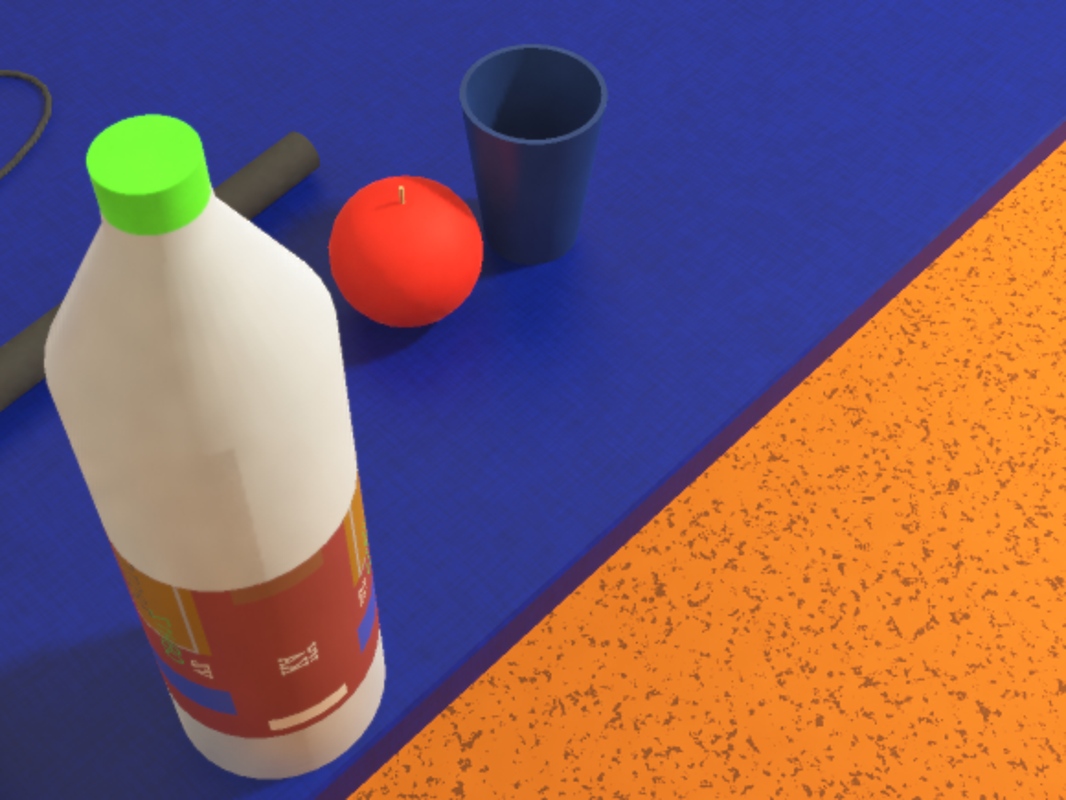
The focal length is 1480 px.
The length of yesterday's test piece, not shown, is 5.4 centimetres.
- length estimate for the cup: 11 centimetres.
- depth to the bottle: 42.9 centimetres.
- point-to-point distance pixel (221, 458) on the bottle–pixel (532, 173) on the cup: 32.2 centimetres.
